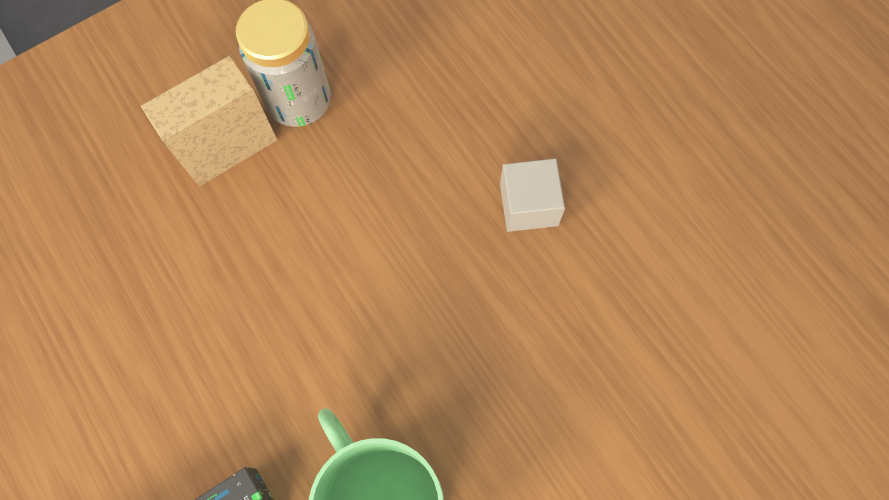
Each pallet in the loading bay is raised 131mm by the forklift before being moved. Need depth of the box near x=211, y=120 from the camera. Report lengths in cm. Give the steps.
Actual span: about 7.9 cm
Edge pixels: (167, 147), (255, 95)
Apparent span = sqrt((255 - 167)^2 + (147 - 95)^2) = 102 px
Focal length: about 770 px
Distance from the camera = focal length * actual span / apparent span = 770 * 7.9 / 102 = 59.6 cm
